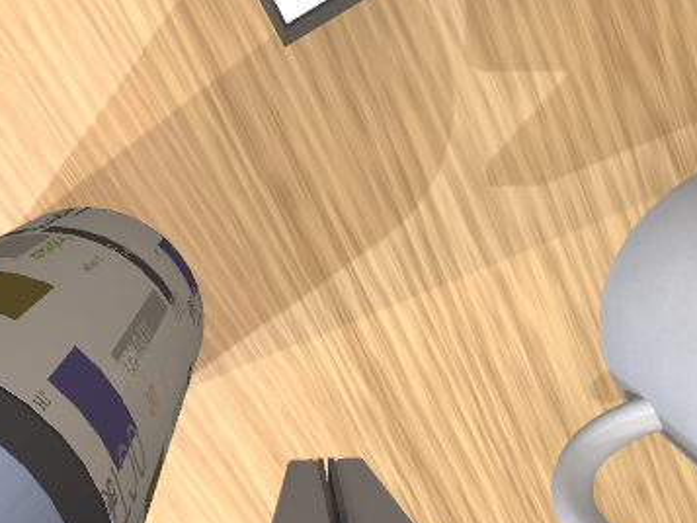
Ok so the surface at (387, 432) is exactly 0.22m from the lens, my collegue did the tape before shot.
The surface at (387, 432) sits 0.22m from the camera.
